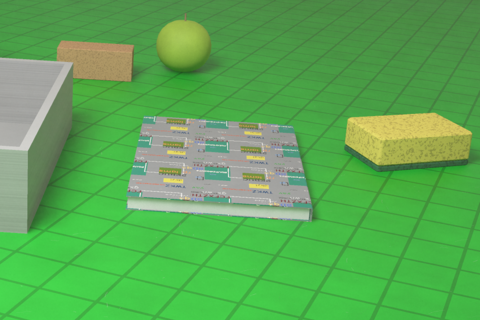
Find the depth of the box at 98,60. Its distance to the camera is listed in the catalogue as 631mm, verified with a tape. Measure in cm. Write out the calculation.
Distance from the camera ~ 63.1 cm (your figure)
Answer: 63.1 cm
